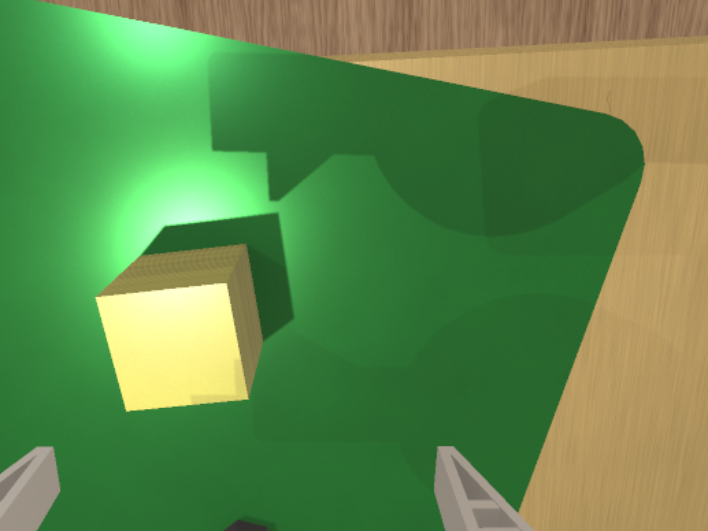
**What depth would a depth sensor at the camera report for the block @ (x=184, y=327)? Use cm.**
14.1 cm

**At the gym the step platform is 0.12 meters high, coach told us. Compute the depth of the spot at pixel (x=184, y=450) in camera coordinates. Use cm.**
19.4 cm

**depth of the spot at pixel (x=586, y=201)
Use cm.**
16.9 cm

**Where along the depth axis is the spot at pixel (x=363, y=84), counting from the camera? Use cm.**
15.6 cm

